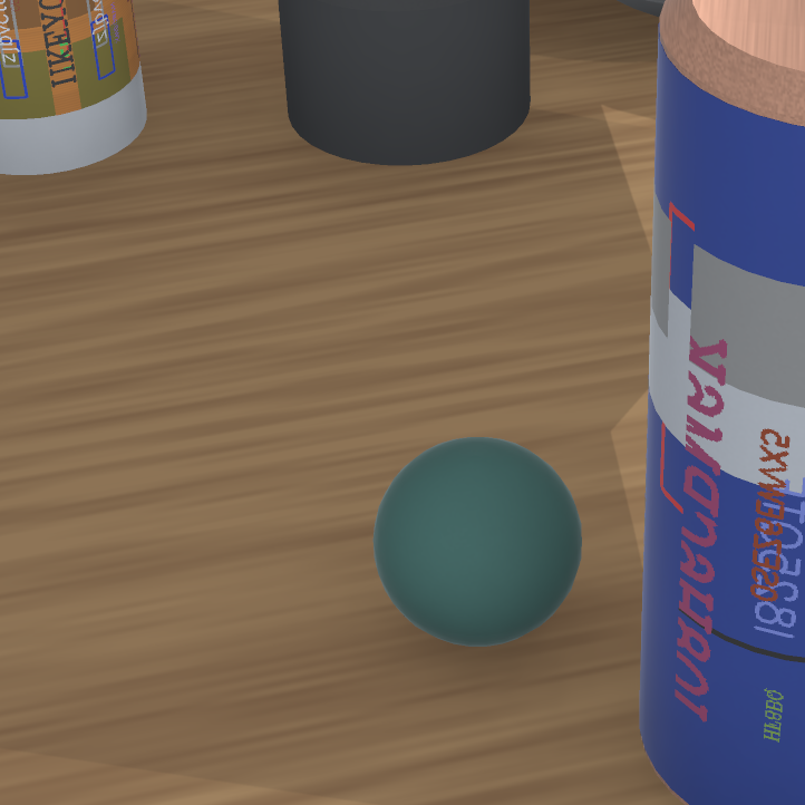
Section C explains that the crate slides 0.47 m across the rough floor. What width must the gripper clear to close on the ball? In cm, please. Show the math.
Depth ≈ 35.8 cm
Opposite edges: (374, 541), (581, 541)
Size in the image = 581 - 374 = 207 px
Focal length ≈ 2130 px
Physical size = depth · size in the image / focal length = 35.8 · 207 / 2130 = 3.5 cm
